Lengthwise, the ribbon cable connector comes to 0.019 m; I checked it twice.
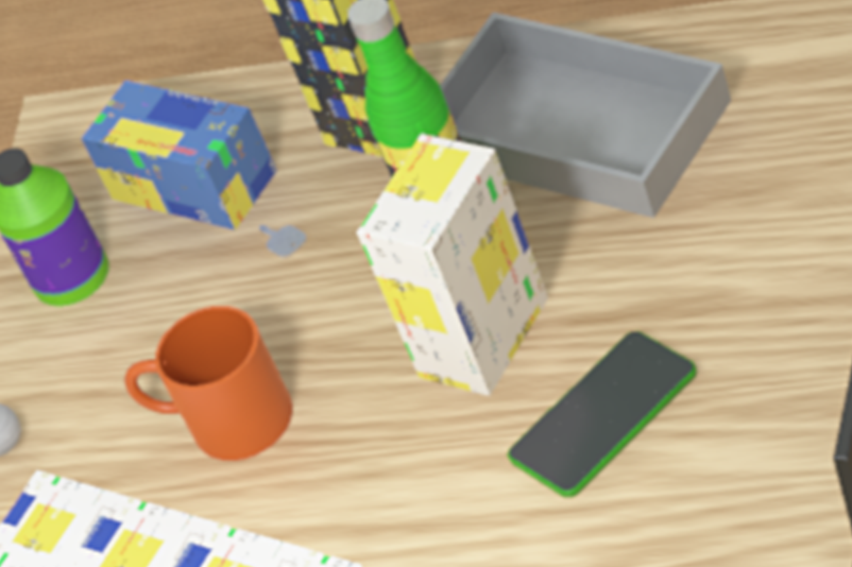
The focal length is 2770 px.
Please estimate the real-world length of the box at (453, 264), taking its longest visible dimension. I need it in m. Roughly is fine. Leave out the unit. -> 0.2
